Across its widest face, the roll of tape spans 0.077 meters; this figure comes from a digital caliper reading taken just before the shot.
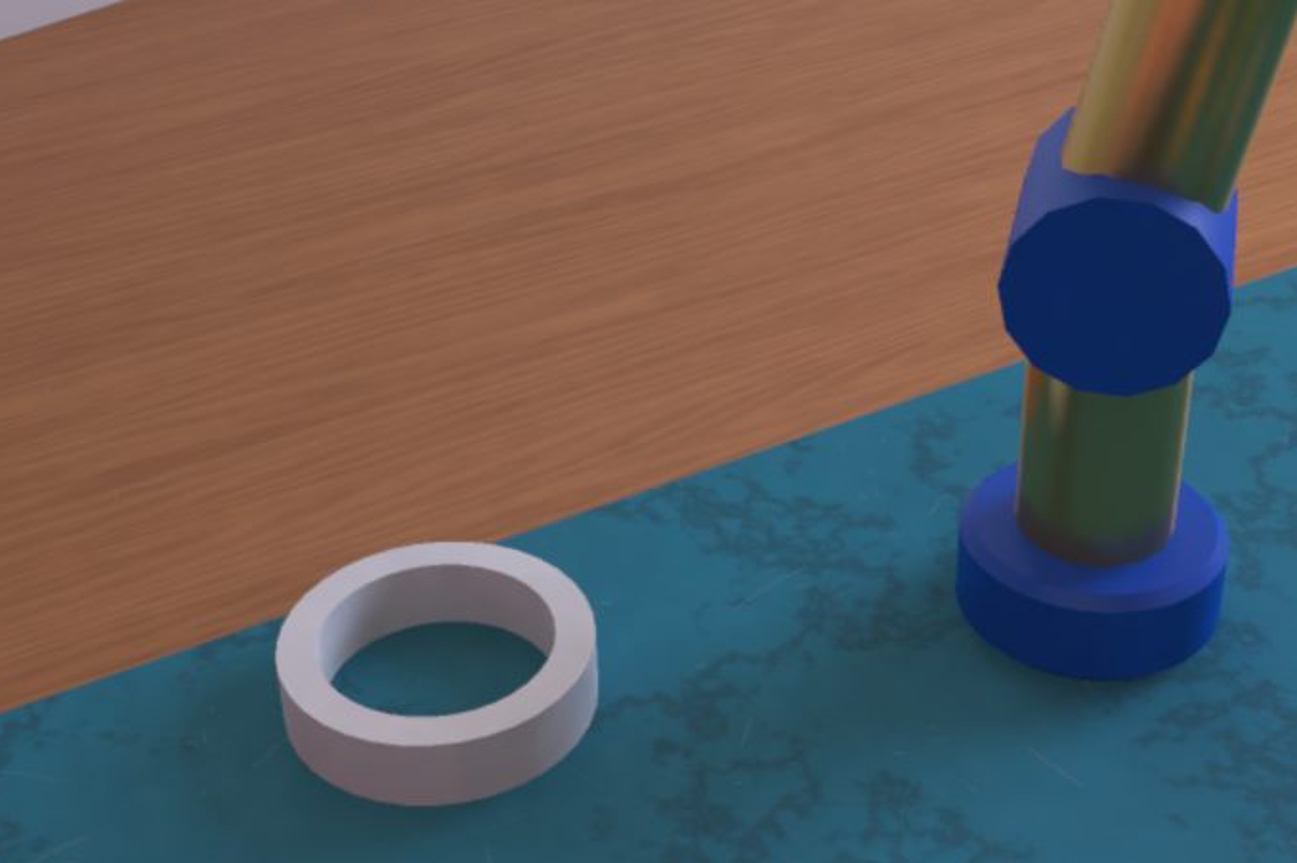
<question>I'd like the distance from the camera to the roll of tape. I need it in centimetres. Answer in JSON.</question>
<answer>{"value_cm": 49.1}</answer>
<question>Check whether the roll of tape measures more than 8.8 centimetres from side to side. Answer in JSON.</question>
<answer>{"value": false}</answer>
